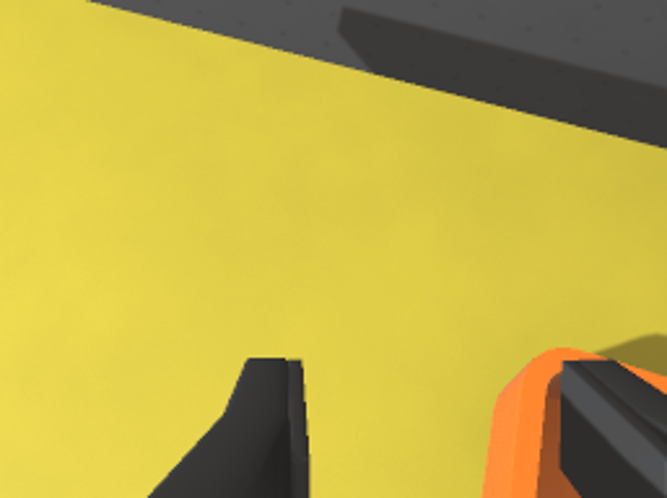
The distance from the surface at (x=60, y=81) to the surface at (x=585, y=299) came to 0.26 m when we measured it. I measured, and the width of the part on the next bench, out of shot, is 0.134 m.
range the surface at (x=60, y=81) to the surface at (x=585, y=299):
0.26 m
